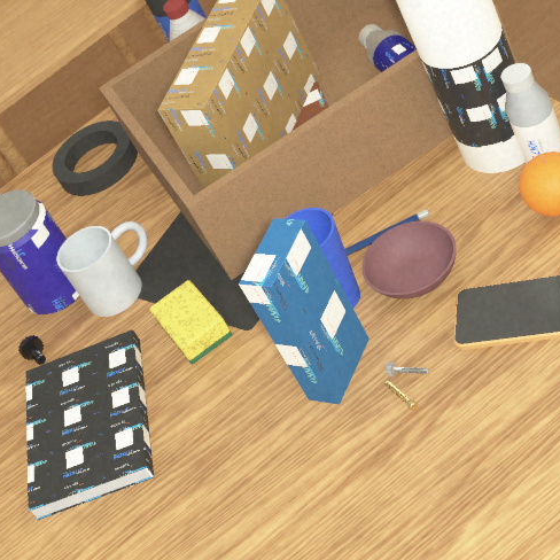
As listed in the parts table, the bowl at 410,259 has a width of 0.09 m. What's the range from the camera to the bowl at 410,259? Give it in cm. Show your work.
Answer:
True size = 9.0 cm (as stated)
Endpoints: (363, 260), (455, 260)
Apparent size = 455 - 363 = 92 px
Focal length ≈ 1430 px
Depth = focal length * true size / apparent size = 1430 * 9.0 / 92 = 139.9 cm
